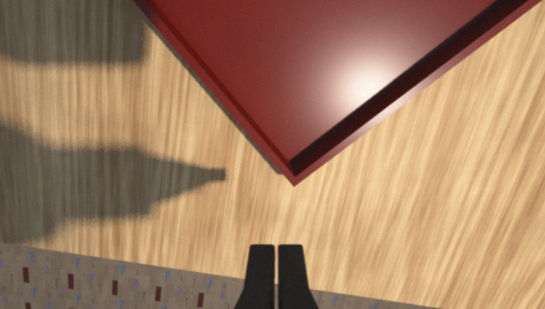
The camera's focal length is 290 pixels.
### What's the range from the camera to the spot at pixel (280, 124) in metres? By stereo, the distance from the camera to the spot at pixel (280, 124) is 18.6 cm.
0.186m

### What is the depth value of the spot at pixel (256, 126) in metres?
0.179m

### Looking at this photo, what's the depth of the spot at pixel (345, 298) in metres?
1.335m

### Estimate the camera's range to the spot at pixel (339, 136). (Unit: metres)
0.179m

